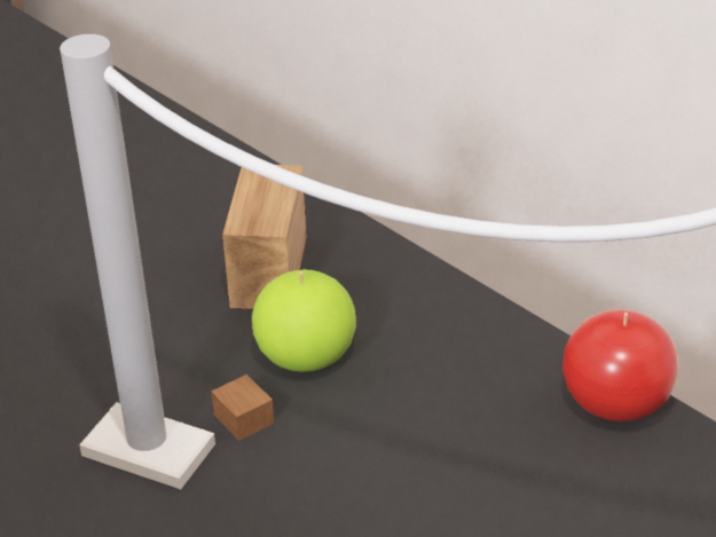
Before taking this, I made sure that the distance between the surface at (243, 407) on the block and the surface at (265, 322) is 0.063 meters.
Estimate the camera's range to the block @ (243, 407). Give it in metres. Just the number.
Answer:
0.991
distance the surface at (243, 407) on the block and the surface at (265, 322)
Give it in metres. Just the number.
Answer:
0.063
